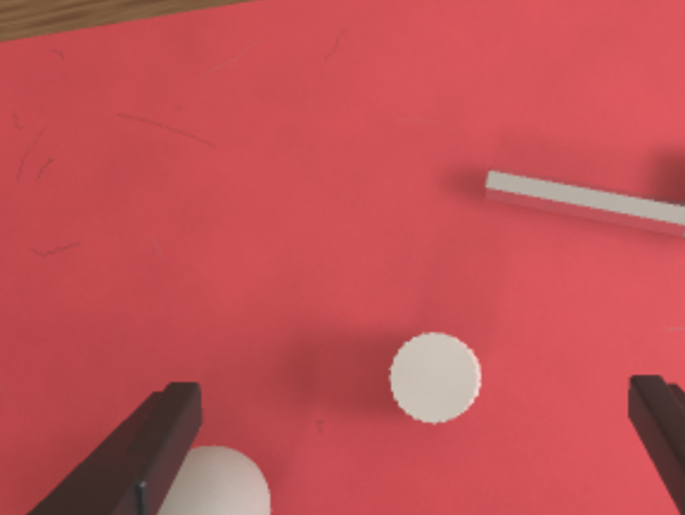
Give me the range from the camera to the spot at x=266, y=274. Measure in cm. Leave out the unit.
23.2
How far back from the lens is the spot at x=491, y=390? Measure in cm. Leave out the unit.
21.4
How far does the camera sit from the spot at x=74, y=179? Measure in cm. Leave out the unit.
24.8
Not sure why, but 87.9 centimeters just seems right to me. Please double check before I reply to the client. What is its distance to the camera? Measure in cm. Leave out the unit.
24.8
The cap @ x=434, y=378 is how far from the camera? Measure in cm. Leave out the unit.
20
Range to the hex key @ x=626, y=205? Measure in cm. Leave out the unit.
20.5
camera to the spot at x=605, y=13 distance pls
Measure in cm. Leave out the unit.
22
